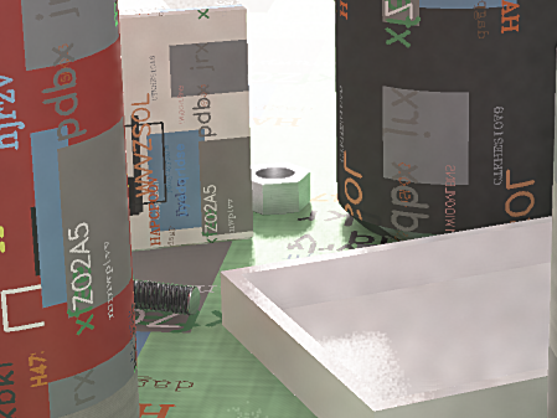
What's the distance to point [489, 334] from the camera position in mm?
493 mm.
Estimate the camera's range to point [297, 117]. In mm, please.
693 mm.
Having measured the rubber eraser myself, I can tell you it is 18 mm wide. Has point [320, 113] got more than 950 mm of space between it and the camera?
No.
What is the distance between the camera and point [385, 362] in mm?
478 mm.
